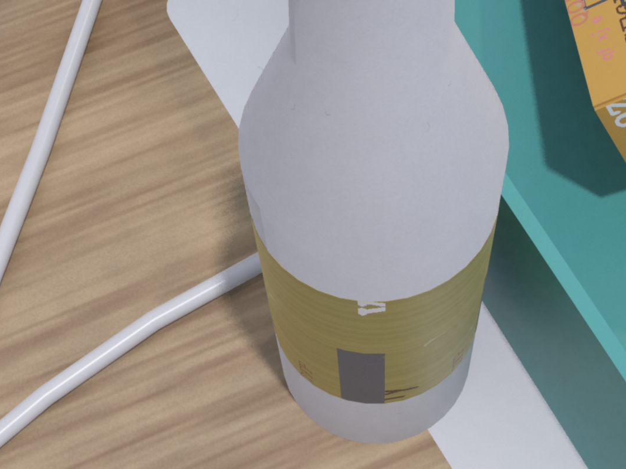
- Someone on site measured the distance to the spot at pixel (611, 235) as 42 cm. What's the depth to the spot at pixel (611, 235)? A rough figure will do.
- 42 cm, going by the figure you gave.
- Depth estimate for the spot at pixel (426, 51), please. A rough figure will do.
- It's 23 cm away.
